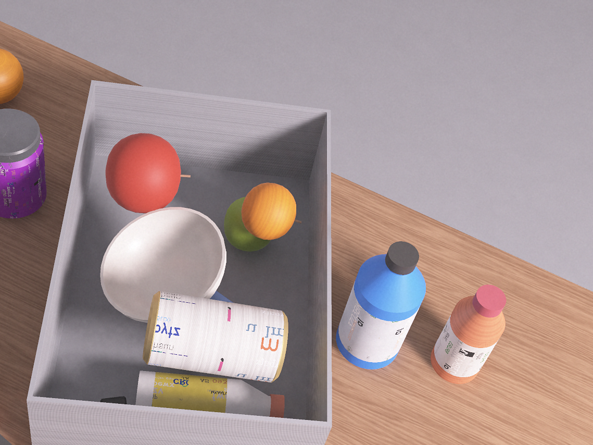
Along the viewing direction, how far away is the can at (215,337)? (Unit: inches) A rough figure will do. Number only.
34
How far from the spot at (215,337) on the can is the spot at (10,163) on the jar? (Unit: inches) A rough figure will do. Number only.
12
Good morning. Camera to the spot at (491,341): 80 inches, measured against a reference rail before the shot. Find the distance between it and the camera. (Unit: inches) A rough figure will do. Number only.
80
